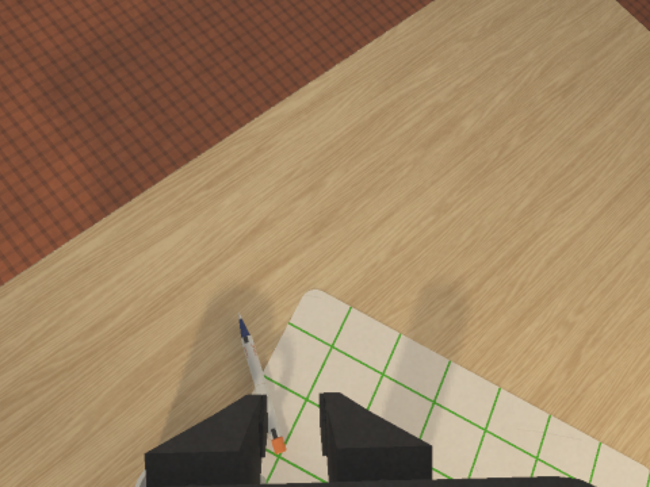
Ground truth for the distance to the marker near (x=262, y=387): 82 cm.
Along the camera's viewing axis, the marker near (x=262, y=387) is 82 cm out.
